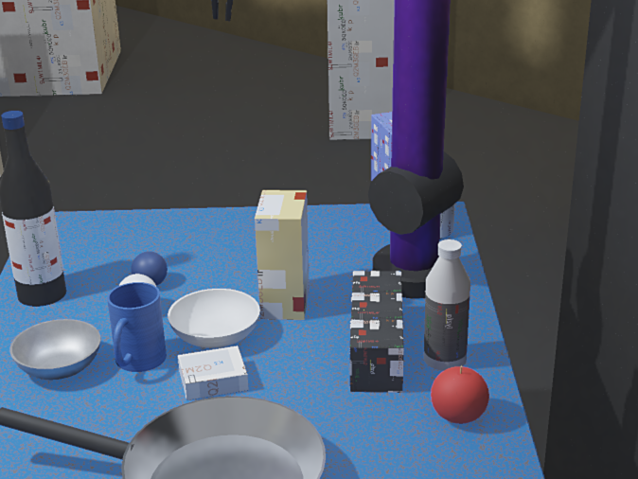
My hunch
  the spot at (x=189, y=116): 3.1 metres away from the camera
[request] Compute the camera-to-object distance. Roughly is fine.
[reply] 4.1 metres
